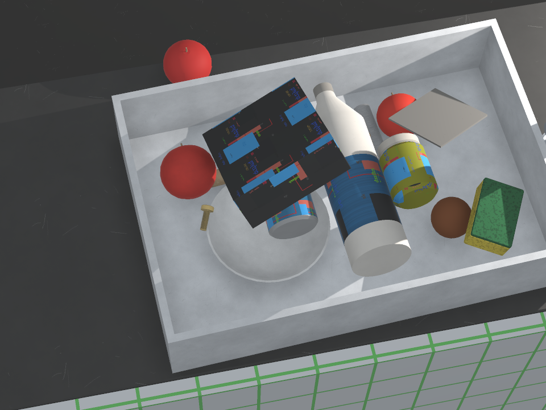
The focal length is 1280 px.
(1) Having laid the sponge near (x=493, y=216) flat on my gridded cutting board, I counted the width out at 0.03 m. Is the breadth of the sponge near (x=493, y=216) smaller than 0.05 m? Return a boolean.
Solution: True
